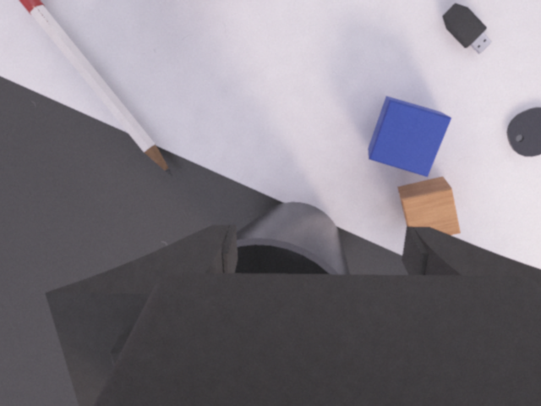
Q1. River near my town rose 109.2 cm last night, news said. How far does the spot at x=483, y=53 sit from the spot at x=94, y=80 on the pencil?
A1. 22 cm

